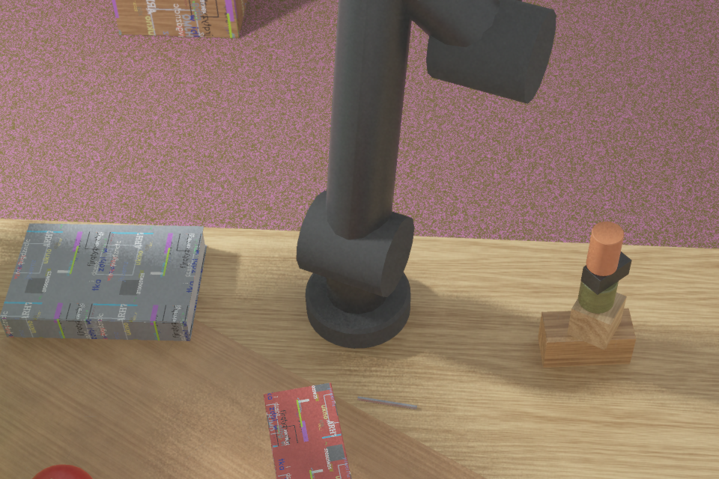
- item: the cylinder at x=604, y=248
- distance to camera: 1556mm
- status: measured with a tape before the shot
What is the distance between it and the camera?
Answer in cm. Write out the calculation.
Depth = 155.6 cm (your figure)
Answer: 155.6 cm
